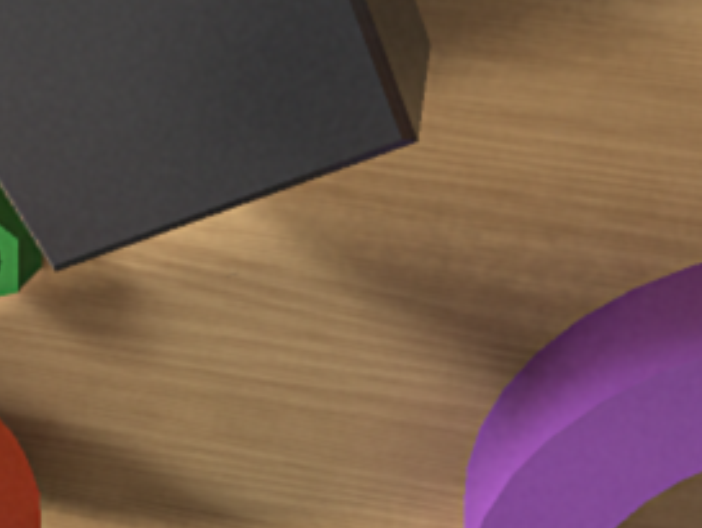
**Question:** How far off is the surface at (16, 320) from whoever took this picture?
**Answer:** 15.4cm or so.

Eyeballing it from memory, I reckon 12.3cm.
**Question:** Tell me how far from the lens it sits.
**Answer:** Roughly 15.4cm.

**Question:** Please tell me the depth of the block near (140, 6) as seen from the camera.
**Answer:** I'd say 7.6cm.

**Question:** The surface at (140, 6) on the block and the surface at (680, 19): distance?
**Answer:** Looks like 7.8cm.

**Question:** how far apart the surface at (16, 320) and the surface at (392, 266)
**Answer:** Straight line: 7.8cm.

